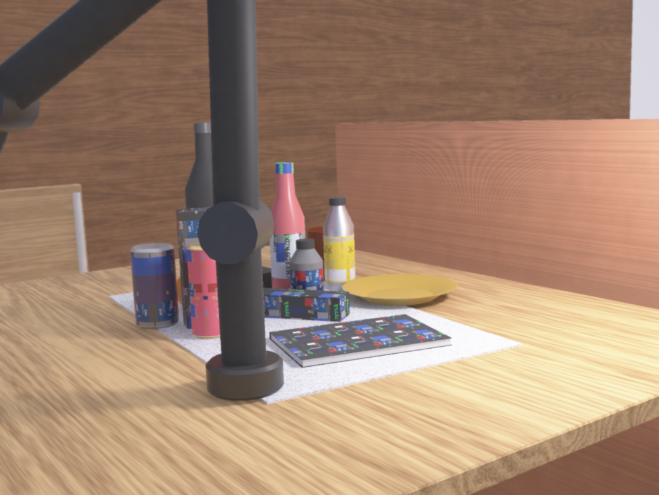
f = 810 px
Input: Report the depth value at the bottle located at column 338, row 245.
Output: 142 centimeters
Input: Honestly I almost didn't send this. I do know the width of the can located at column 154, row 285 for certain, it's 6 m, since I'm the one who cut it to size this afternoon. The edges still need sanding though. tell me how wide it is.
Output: That 6 m doesn't fit this picture. I'd estimate 6 centimeters.
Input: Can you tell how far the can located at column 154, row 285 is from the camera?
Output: 120 centimeters
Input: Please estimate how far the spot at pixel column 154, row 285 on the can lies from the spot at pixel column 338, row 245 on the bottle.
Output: 35 centimeters
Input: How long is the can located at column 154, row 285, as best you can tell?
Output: 13 centimeters
